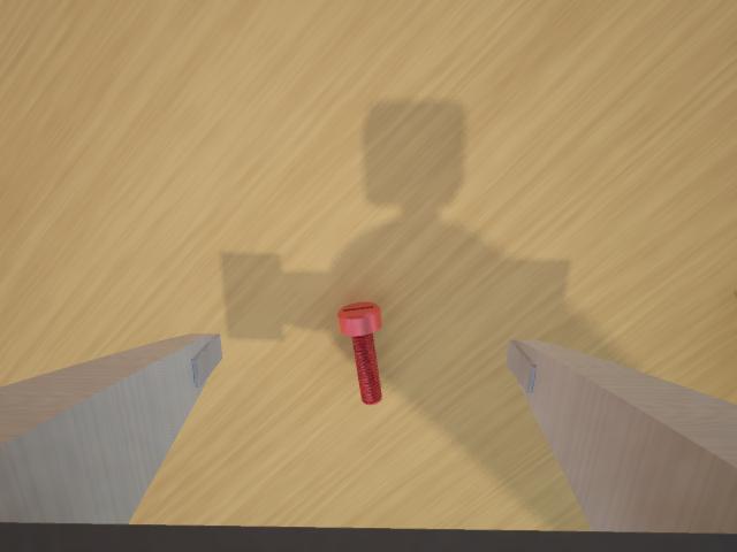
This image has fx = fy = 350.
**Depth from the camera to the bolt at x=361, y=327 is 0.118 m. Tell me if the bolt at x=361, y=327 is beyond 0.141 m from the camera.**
No.

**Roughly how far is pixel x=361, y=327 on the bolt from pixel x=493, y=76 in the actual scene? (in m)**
0.091

